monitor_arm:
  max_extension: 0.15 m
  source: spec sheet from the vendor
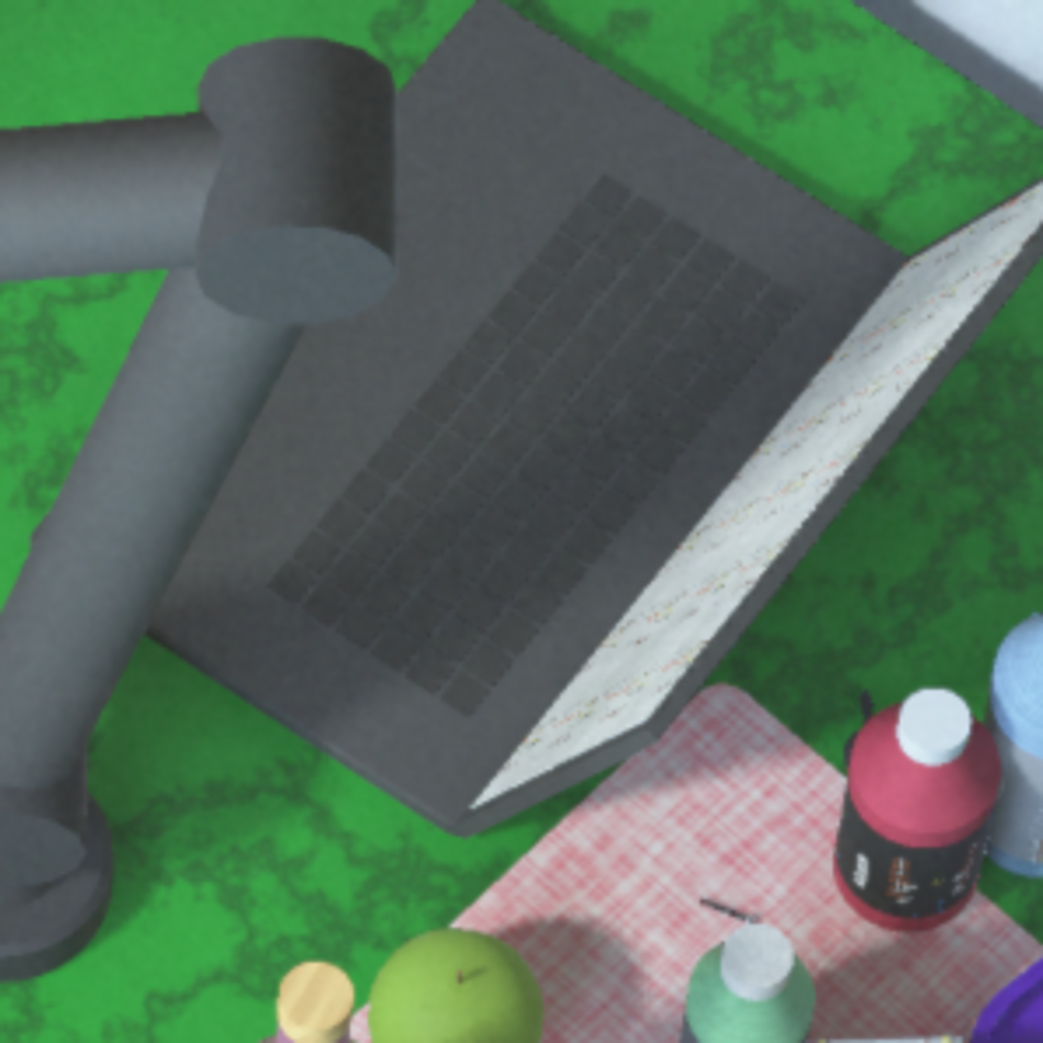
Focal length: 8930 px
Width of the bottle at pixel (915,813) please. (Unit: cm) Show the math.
Distance from the camera ≈ 385.5 cm
Endpoints: (843, 795), (988, 824)
Apparent size = √((988 - 843)² + (824 - 795)²) = 148 px
Physical size = distance from the camera × apparent size / focal length = 385.5 × 148 / 8930 = 6.4 cm
